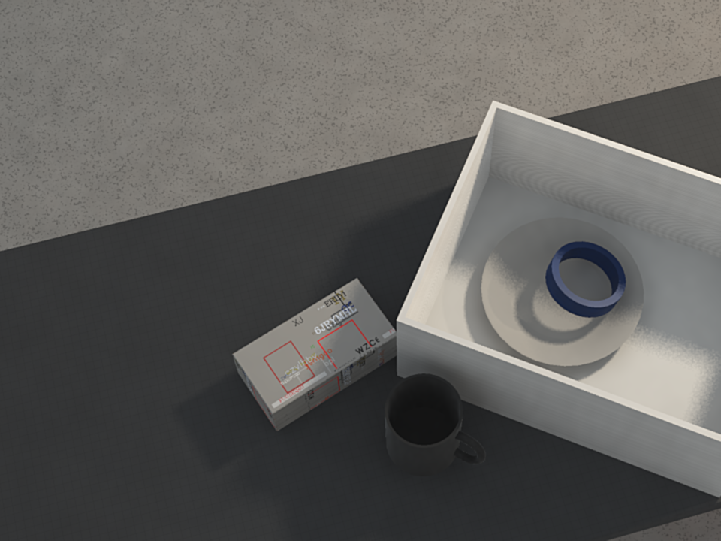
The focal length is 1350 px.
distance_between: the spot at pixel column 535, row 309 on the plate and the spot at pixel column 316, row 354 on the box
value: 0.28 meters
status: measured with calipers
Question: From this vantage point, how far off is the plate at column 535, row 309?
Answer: roughly 1.64 meters

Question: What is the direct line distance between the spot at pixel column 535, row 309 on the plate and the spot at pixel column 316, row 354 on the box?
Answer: 0.28 meters

